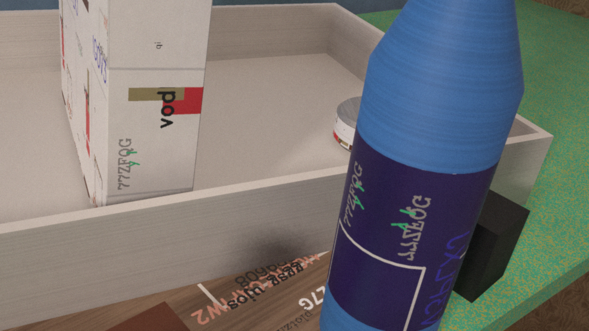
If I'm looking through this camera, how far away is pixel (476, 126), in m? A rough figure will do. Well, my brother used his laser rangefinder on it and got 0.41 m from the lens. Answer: The distance between the lens and pixel (476, 126) is 0.41 m.
